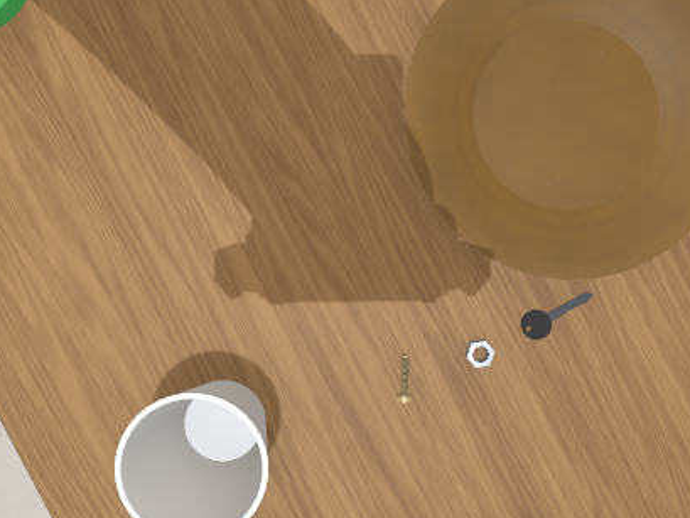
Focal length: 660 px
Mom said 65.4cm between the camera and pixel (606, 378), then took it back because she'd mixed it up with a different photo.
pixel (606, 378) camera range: 43.5cm
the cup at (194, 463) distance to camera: 41.7cm
